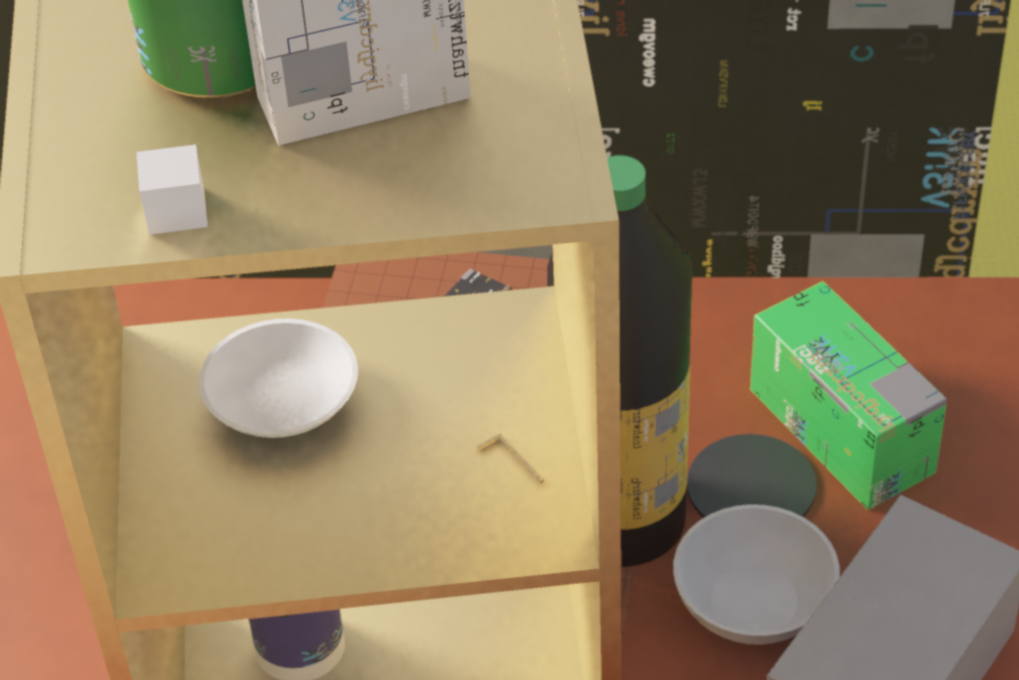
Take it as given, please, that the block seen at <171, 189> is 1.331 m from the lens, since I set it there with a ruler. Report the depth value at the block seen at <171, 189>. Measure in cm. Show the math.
Depth = 133.1 cm (your figure)
No estimate is needed, so the answer is 133.1 cm.
